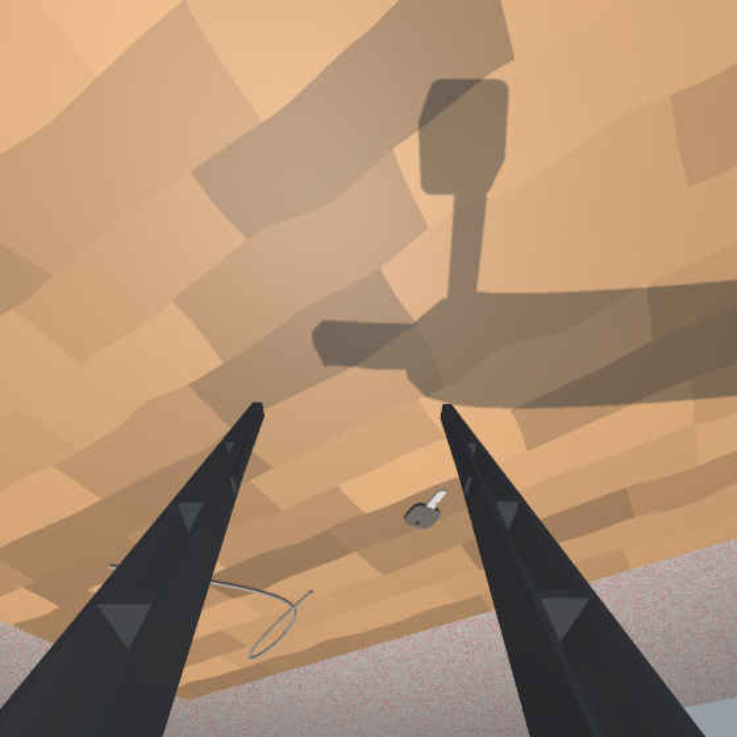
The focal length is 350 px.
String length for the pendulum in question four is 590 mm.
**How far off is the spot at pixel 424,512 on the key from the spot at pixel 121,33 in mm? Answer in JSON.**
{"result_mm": 317}

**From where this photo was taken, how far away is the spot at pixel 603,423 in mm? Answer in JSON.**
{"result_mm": 241}

